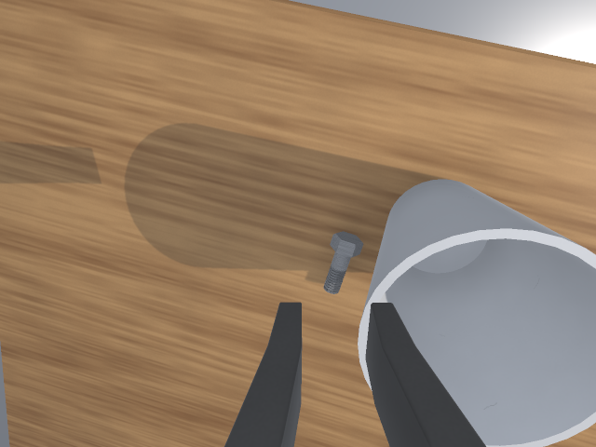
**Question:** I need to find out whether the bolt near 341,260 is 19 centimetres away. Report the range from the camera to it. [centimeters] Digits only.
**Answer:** 22.8

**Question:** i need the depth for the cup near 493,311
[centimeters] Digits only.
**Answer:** 18.7

